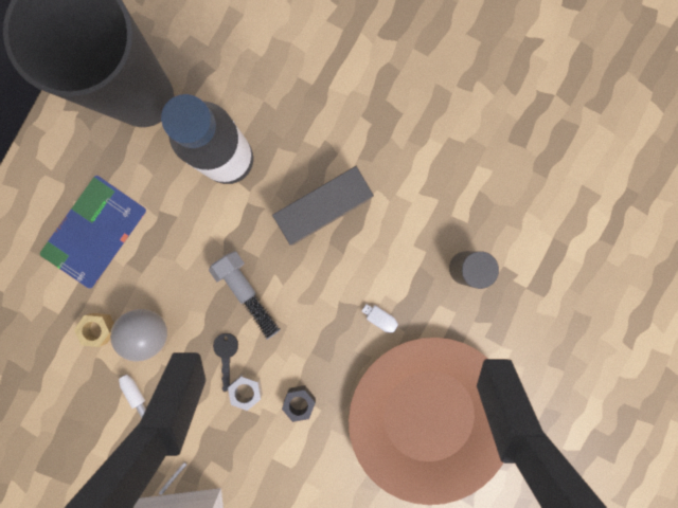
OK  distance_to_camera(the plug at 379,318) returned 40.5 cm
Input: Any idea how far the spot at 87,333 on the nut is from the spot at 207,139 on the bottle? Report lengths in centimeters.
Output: Straight line: 23.7 cm.
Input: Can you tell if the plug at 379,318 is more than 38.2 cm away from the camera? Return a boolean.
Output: true
